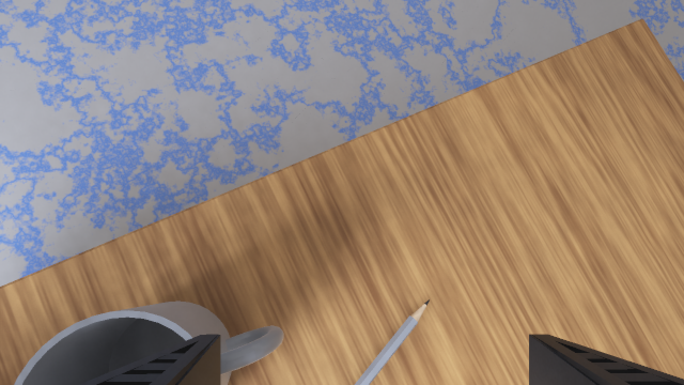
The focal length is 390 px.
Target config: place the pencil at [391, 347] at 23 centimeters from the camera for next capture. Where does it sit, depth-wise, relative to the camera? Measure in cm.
30.4
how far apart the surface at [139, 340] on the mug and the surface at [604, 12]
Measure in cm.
163
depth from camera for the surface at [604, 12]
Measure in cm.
132.4
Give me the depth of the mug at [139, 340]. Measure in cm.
27.6
